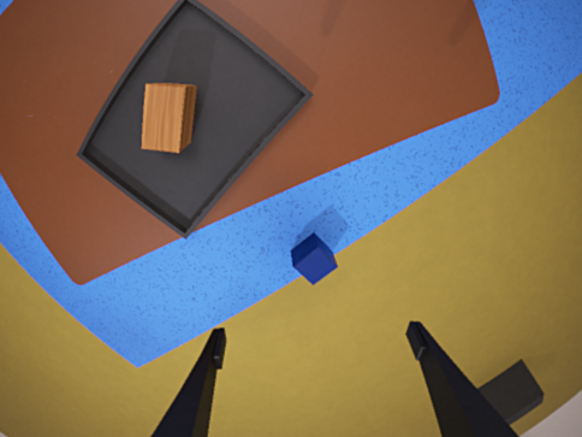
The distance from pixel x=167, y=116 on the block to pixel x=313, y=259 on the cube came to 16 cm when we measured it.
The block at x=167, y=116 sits 18.6 cm from the camera.
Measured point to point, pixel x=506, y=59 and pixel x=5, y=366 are 297.4 cm apart.
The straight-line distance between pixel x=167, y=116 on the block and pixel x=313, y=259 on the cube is 16 cm.
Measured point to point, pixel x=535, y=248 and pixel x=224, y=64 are 172.6 cm apart.
